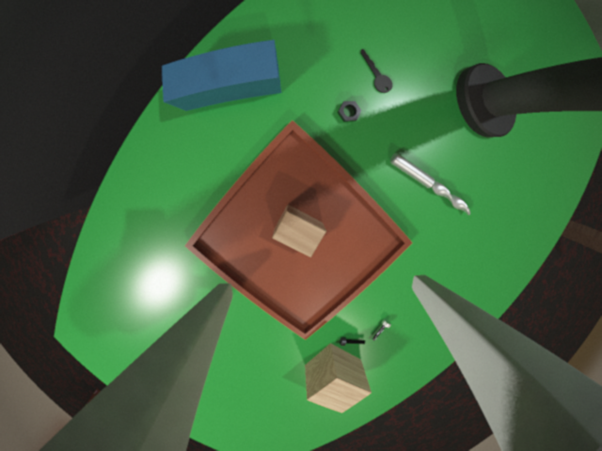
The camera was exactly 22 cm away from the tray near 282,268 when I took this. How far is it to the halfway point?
11 cm
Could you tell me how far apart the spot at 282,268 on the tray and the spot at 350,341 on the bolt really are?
10.8 cm
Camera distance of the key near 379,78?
17.9 cm
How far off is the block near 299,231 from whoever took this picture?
18.5 cm
